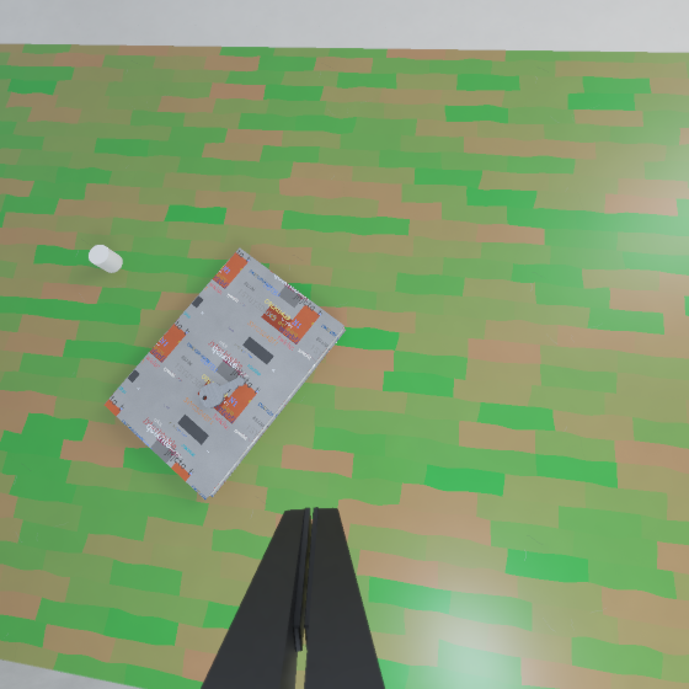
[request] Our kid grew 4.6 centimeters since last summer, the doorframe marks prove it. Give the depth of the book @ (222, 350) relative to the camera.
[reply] approximately 35.1 centimeters
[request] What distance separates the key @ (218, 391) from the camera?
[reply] approximately 33.9 centimeters
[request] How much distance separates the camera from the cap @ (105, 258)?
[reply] approximately 37.4 centimeters
